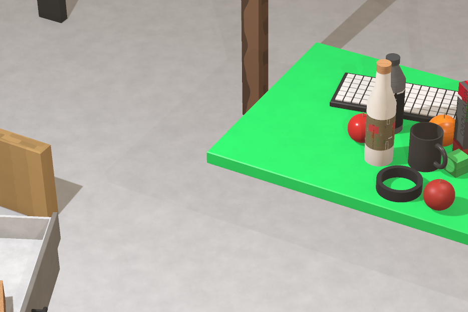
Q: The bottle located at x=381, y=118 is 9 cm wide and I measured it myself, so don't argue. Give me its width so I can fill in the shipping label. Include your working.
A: Physical size = 9.0 cm, as given
So the width is 9.0 cm.
